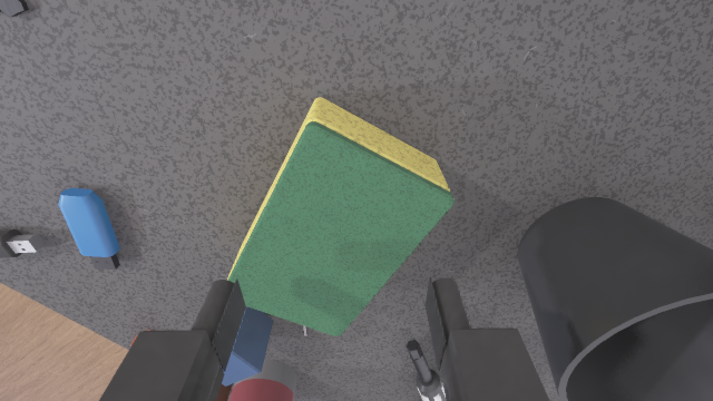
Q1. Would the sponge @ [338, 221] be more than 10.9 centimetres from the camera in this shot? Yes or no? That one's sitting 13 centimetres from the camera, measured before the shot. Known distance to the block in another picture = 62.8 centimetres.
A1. yes

